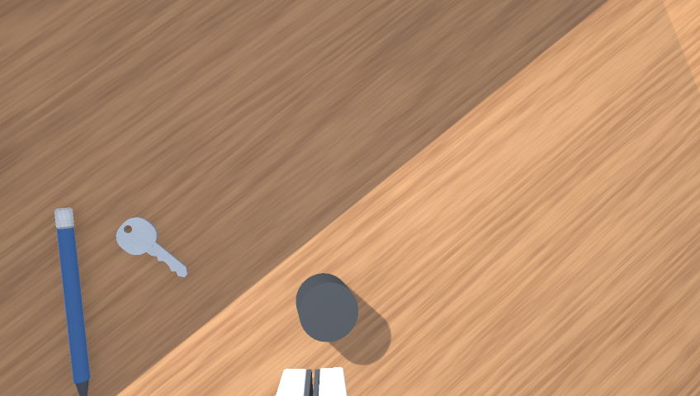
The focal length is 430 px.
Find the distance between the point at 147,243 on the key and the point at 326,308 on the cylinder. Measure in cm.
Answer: 9.8 centimetres
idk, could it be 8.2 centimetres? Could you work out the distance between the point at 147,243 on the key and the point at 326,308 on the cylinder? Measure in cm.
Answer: 9.8 centimetres
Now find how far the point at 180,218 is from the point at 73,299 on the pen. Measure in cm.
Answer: 6.3 centimetres
